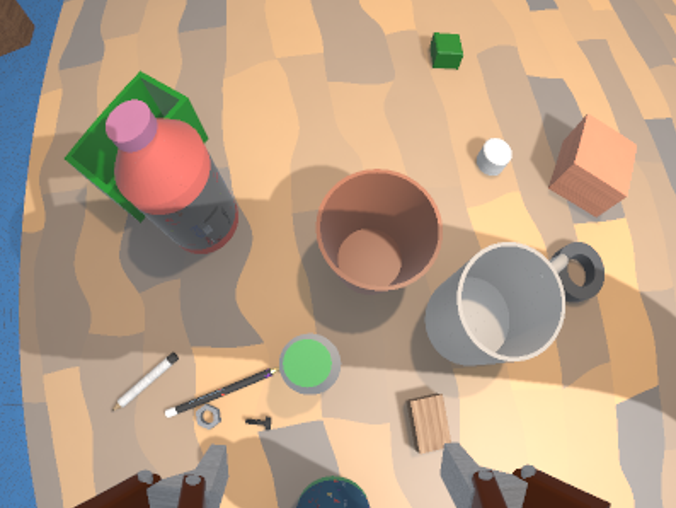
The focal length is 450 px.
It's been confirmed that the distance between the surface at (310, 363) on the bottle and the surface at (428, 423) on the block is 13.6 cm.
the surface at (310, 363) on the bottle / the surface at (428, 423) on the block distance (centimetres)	13.6
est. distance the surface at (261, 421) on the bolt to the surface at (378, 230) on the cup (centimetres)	19.7
